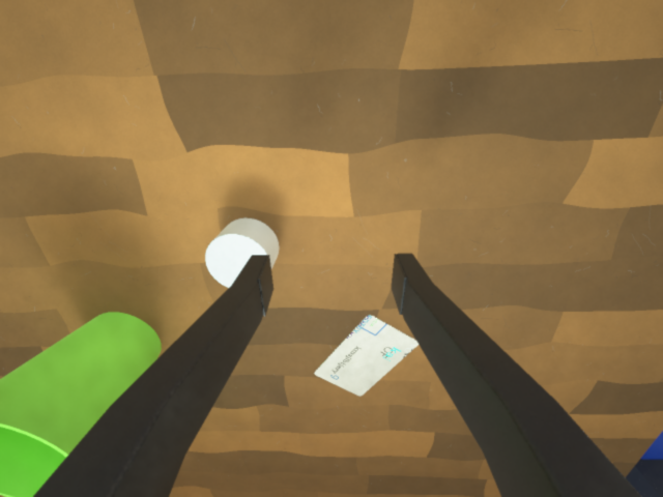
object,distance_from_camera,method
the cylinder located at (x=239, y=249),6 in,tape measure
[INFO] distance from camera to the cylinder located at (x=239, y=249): 6 in
